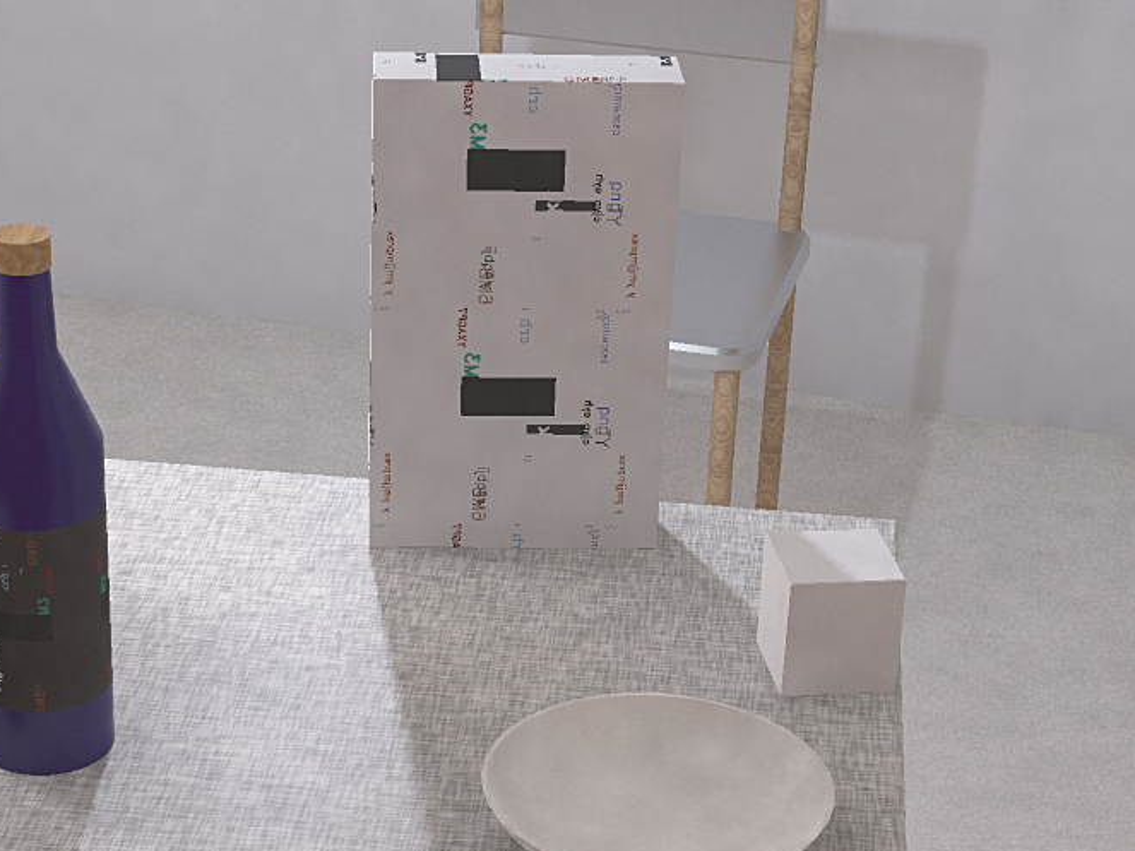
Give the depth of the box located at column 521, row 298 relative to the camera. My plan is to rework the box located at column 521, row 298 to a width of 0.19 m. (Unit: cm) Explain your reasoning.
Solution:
True span ≈ 18.5 cm
Edges: (369, 299), (671, 303)
Span in pixels = √((671 - 369)² + (303 - 299)²) = 302 px
Focal length ≈ 2790 px
Depth = focal length × true span / span in pixels = 2790 × 18.5 / 302 = 170.9 cm
